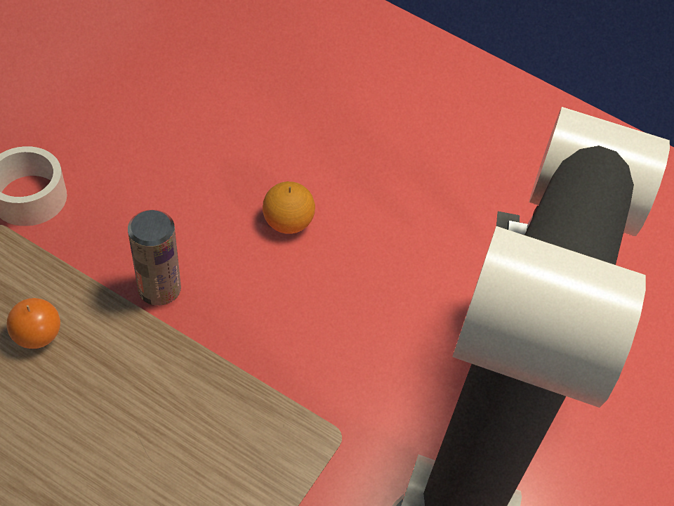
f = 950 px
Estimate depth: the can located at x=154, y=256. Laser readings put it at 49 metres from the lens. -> That 49 metres doesn't fit this picture. I'd estimate 1.107 metres.
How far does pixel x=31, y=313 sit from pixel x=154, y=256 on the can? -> 0.157 metres
